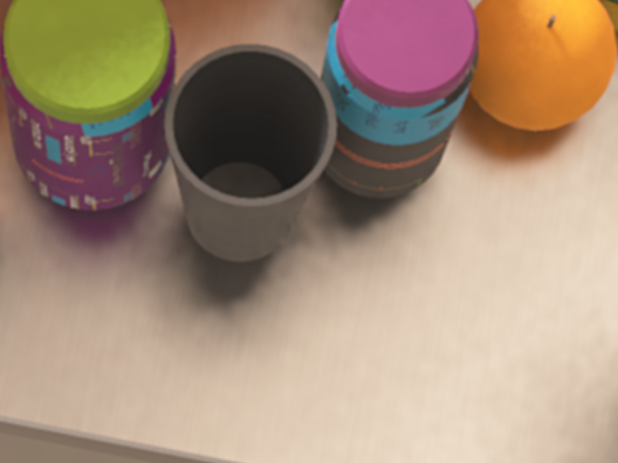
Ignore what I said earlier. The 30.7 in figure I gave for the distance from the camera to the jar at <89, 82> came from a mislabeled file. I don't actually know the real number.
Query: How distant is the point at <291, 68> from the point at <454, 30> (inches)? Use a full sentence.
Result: Measured point to point, the point at <454, 30> and the point at <291, 68> are 2.6 in apart.
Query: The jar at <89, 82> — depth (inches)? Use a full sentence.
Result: The camera sees the jar at <89, 82> at a depth of 37.9 in.
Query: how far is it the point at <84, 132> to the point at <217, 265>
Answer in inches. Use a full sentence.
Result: The direct distance between the point at <84, 132> and the point at <217, 265> works out to 4.8 in.
